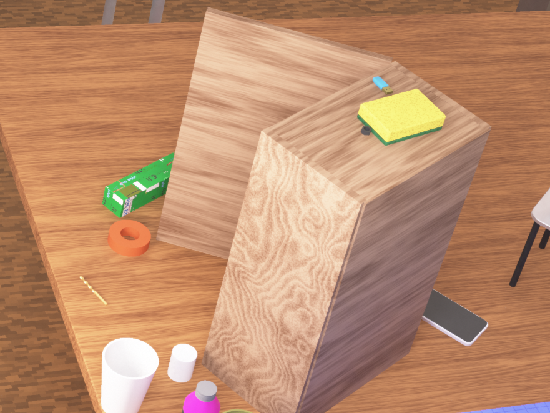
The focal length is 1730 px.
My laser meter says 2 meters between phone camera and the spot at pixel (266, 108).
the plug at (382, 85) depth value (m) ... 1.89
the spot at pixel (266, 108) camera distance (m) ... 2
